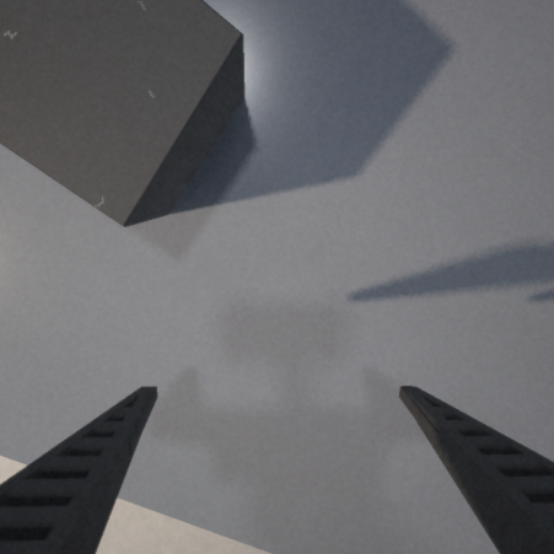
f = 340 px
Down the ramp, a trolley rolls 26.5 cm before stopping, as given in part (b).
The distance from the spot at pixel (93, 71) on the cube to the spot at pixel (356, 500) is 23 cm.
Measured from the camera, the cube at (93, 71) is 8.4 cm away.
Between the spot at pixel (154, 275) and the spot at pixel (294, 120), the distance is 9.1 cm.
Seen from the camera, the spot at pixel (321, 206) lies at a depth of 15.5 cm.
